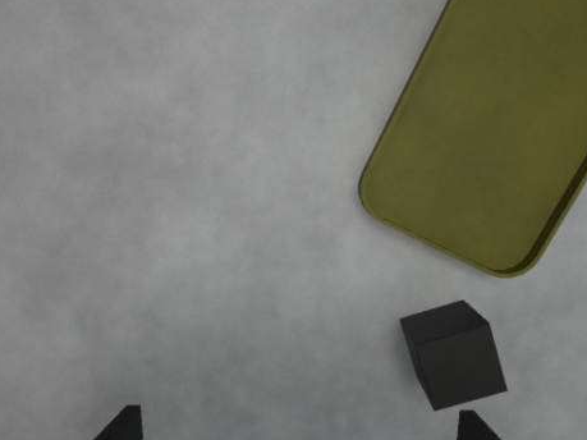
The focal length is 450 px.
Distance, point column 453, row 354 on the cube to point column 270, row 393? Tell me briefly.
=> About 96 mm apart.
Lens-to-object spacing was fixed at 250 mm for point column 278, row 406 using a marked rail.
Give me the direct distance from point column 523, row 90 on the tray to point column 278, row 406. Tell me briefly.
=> 210 mm
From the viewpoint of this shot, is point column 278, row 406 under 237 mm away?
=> No.
